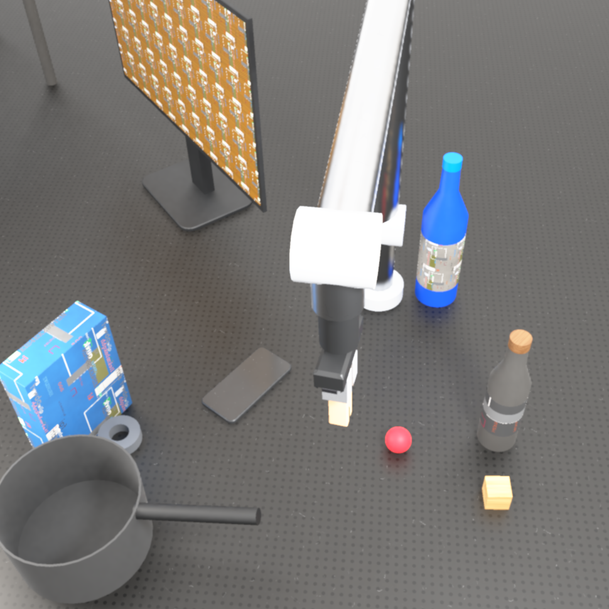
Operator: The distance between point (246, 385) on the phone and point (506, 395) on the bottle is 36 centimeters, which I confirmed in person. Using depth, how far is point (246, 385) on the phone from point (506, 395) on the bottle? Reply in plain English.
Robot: 36 centimeters, as you mentioned.
